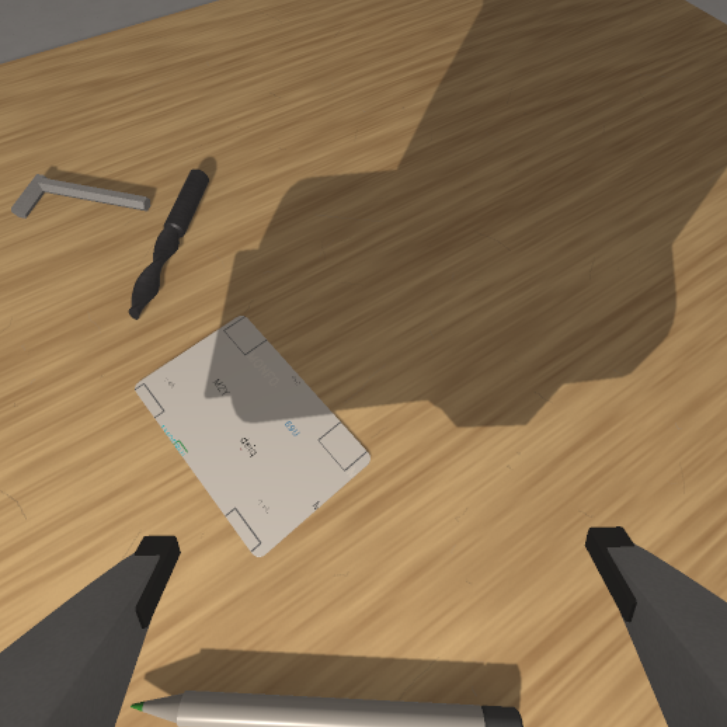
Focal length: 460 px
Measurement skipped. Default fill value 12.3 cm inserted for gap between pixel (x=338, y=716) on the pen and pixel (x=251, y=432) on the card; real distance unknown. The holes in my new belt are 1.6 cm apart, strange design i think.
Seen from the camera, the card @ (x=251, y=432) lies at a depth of 18 cm.
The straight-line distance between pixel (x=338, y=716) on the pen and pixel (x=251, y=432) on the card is 9.4 cm.
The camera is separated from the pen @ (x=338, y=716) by 13.6 cm.
